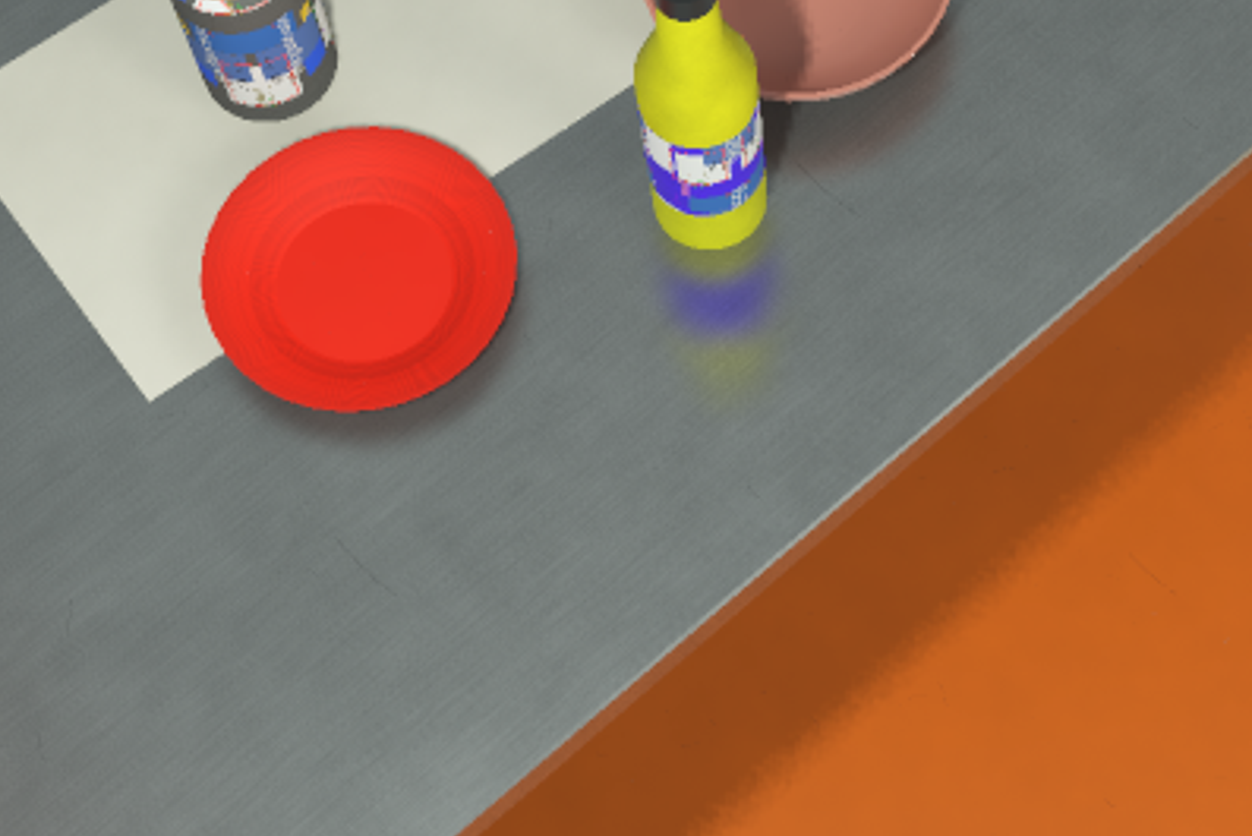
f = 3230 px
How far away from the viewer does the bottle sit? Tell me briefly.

The bottle is at a depth of 1.55 meters.

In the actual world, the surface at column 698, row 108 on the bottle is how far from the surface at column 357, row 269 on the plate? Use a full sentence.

Measured point to point, the surface at column 698, row 108 on the bottle and the surface at column 357, row 269 on the plate are 0.23 meters apart.

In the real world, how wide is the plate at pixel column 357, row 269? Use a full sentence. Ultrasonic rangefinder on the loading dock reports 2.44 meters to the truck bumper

The width of the plate at pixel column 357, row 269 is 0.16 meters.

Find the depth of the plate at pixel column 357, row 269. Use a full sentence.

The camera sees the plate at pixel column 357, row 269 at a depth of 1.68 meters.

